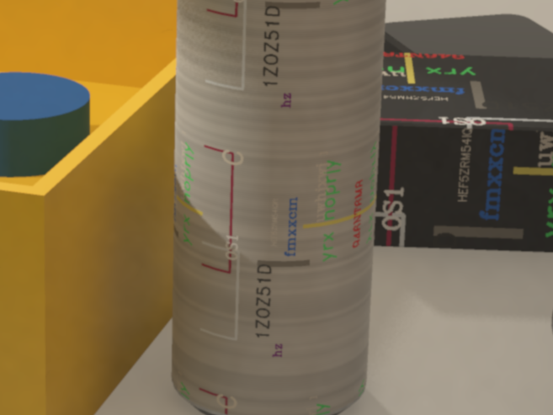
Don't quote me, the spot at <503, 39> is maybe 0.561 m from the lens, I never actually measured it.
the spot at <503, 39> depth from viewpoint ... 0.869 m.
